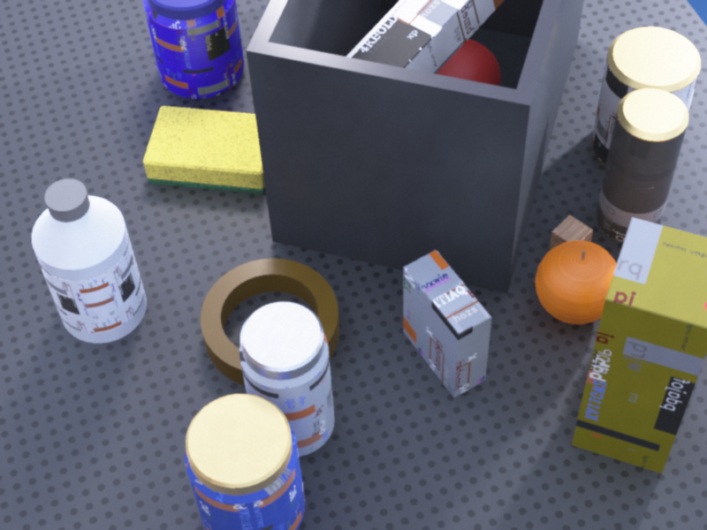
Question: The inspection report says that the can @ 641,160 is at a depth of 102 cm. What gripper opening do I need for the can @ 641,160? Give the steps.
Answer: Depth: about 102.0 cm (as stated)
Edges: (607, 157), (674, 174)
Span in pixels = sqrt((674 - 607)^2 + (174 - 157)^2) = 69 px
Focal length: about 1260 px
Physical span = depth * span in pixels / focal length = 102.0 * 69 / 1260 = 5.6 cm
